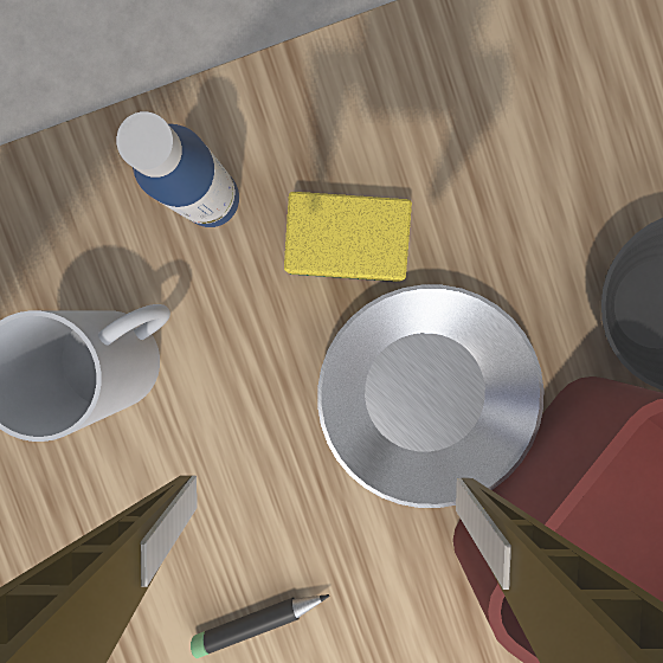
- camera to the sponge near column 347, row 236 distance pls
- 31.4 centimeters
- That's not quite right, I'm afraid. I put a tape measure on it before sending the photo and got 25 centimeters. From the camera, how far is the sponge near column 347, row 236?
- 25 centimeters
